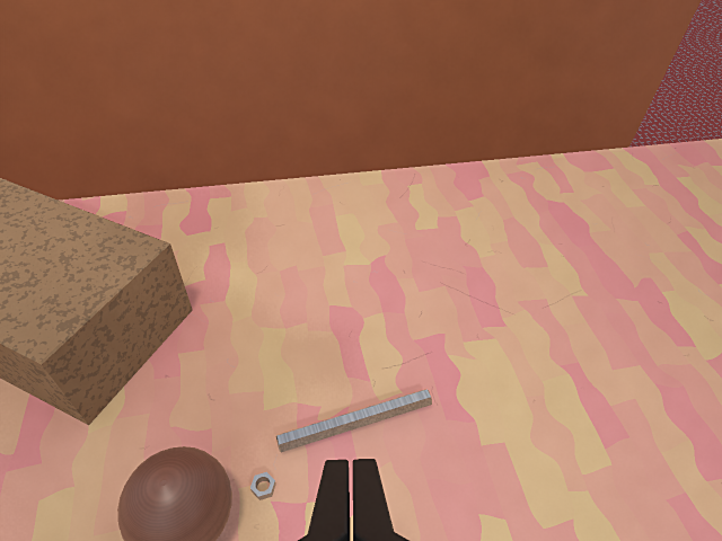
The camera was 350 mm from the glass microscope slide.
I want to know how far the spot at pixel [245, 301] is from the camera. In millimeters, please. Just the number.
302

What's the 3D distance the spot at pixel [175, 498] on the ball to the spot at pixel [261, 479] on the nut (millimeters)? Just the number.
51

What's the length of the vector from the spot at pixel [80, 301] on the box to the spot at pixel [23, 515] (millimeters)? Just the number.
94

